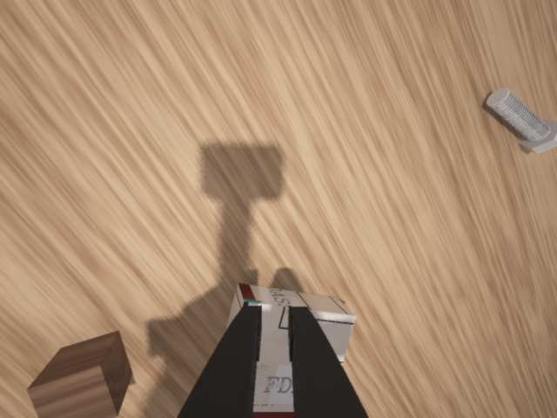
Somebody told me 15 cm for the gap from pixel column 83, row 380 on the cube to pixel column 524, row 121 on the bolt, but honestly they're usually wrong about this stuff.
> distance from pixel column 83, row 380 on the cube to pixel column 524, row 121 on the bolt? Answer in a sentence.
The Euclidean distance from pixel column 83, row 380 on the cube to pixel column 524, row 121 on the bolt measures 34.5 cm.
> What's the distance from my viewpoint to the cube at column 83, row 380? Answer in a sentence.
The range from the camera to the cube at column 83, row 380 is 13.1 cm.
